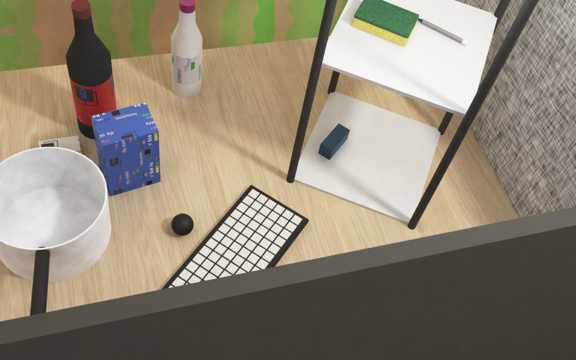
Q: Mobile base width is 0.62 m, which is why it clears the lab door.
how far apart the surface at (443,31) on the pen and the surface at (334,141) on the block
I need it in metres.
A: 0.319 m
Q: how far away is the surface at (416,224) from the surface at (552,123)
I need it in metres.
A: 0.3 m
